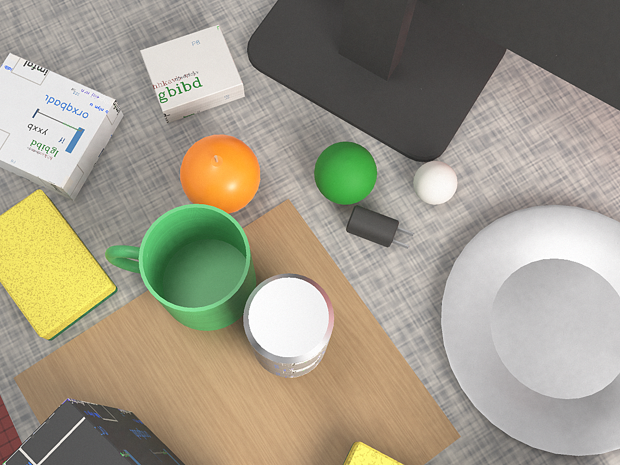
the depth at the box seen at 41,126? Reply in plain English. About 0.664 m.
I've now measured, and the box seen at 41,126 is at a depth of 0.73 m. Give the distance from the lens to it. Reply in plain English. It's 0.73 m, as stated.
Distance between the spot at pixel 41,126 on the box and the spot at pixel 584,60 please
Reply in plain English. It comes to 0.511 m.
